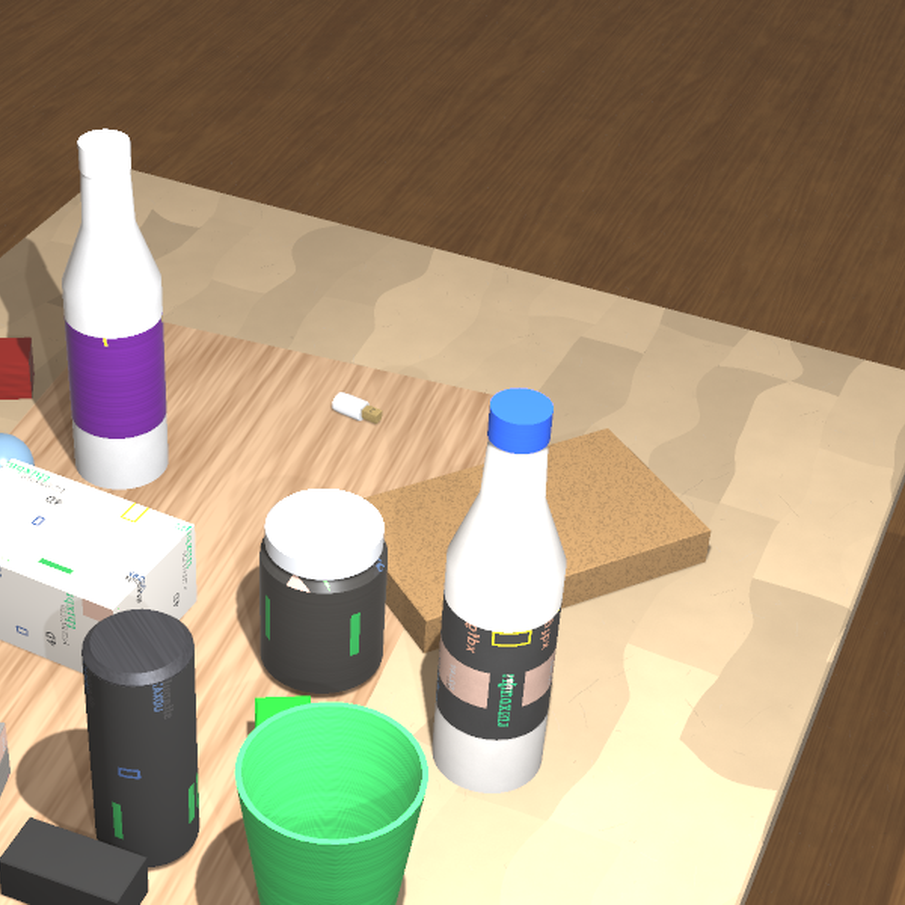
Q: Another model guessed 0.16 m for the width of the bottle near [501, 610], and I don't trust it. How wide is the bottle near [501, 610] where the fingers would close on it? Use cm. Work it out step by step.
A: Distance from the camera ~ 93.3 cm
Edges: (444, 585), (561, 595)
Apparent span = sqrt((561 - 444)**2 + (595 - 585)**2) = 117 px
Focal length ~ 1880 px
True span = distance from the camera * apparent span / focal length = 93.3 * 117 / 1880 = 5.8 cm
